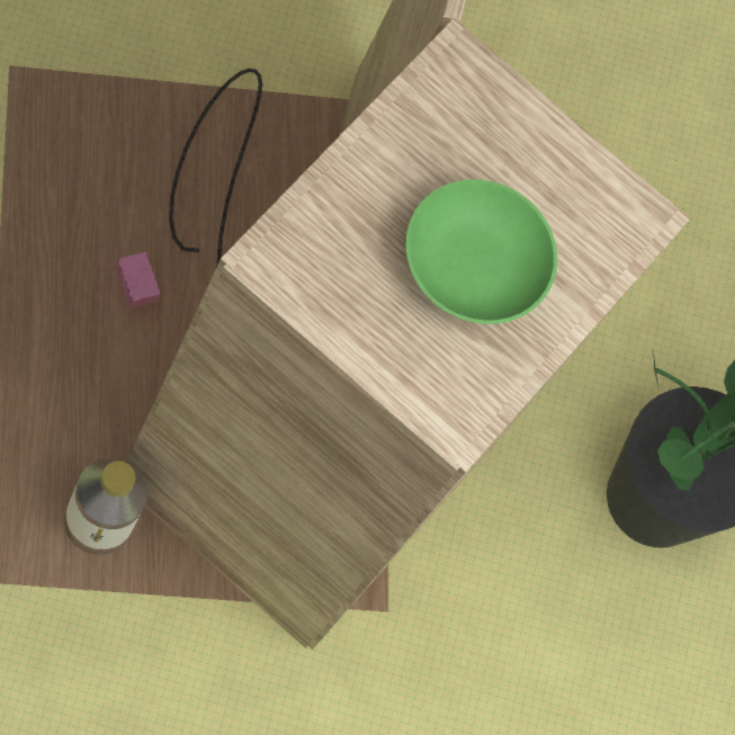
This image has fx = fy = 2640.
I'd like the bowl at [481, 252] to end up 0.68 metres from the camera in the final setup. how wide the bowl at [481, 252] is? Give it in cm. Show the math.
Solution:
Depth ≈ 200.9 cm
Edges: (406, 251), (556, 251)
Size in the image = 556 − 406 = 150 px
True size = depth × size in the image ÷ focal length = 200.9 × 150 ÷ 2640 = 11.4 cm
